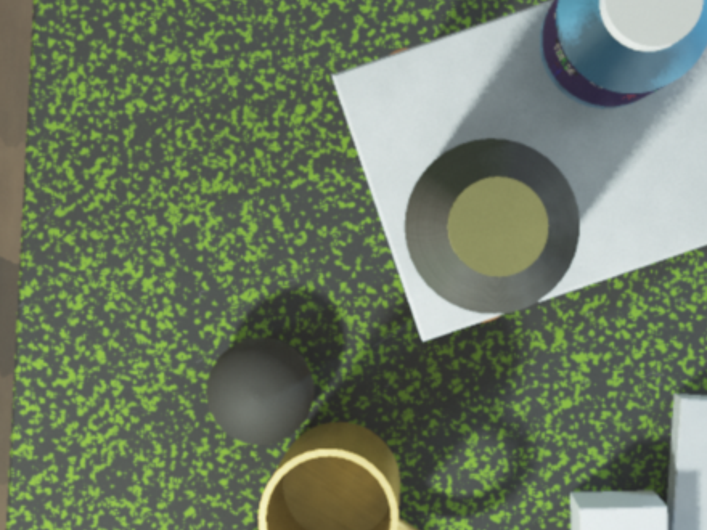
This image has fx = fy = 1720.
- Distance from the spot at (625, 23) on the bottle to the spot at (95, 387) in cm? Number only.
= 50.4
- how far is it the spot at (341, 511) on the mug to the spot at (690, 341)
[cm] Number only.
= 21.1
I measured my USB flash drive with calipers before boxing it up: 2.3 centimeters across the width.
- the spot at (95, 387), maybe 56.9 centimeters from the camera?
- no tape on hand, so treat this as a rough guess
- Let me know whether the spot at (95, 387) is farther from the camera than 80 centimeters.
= yes
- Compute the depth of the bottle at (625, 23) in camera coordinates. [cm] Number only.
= 51.8
